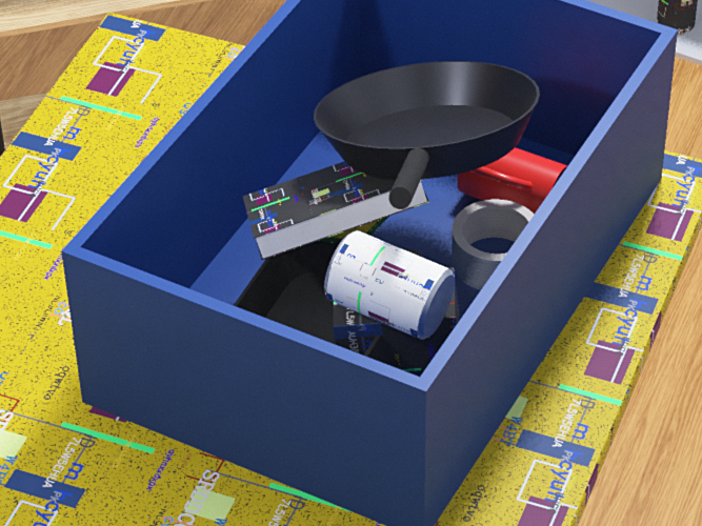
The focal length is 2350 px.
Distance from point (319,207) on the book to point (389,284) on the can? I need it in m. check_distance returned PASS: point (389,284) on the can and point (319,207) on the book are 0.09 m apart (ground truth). I get 0.09 m.
